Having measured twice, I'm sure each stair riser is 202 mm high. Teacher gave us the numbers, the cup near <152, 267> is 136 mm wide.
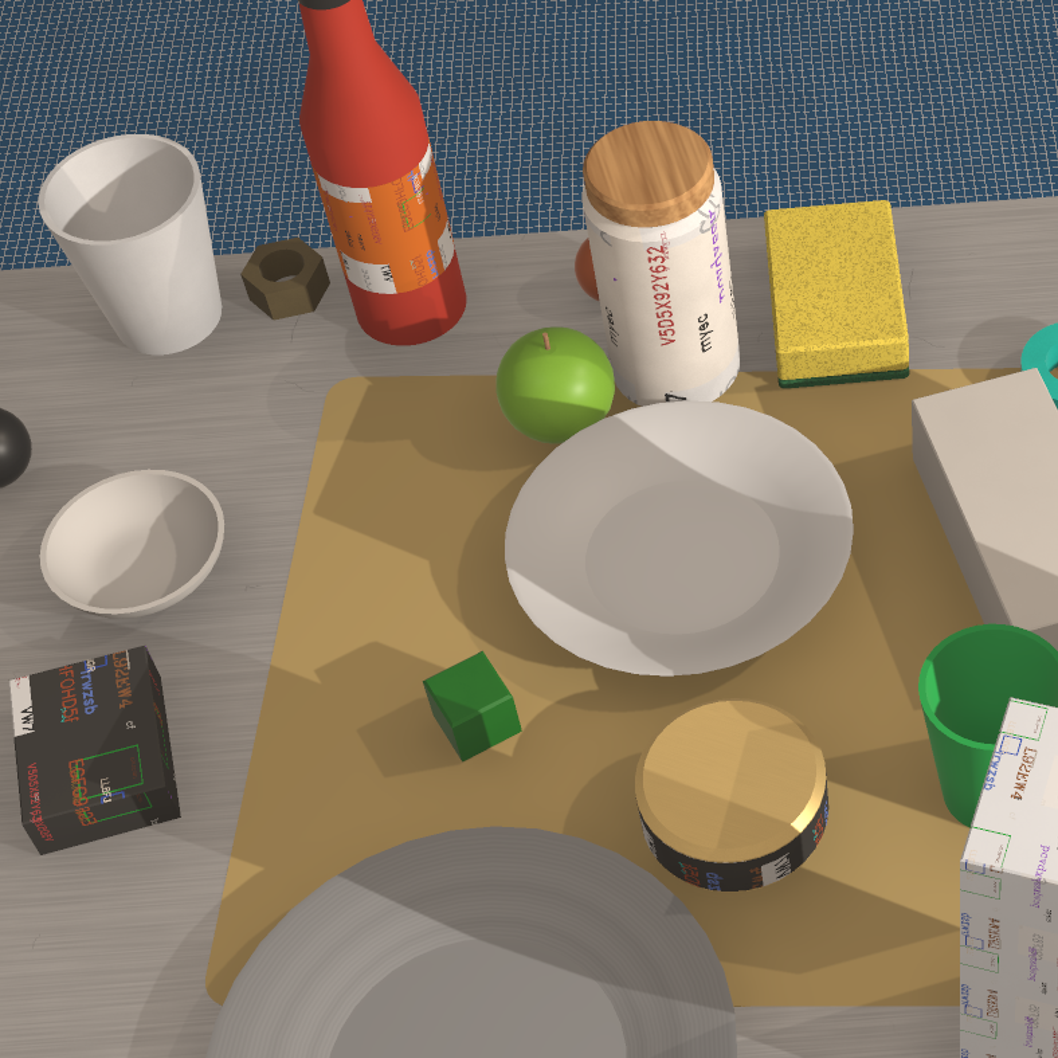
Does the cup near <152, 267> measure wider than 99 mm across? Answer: Yes
